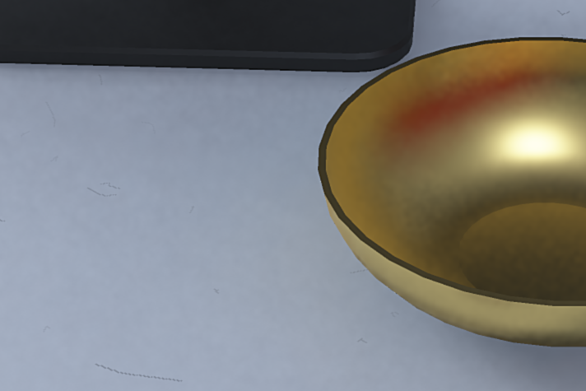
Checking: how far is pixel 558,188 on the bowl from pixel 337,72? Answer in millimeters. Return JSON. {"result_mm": 136}
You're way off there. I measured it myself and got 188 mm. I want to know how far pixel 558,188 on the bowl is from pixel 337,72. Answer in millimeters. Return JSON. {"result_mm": 188}
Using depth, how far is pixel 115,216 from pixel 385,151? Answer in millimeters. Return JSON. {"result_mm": 156}
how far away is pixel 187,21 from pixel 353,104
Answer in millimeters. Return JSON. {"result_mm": 222}
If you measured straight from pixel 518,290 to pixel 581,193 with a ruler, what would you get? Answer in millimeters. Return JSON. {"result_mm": 97}
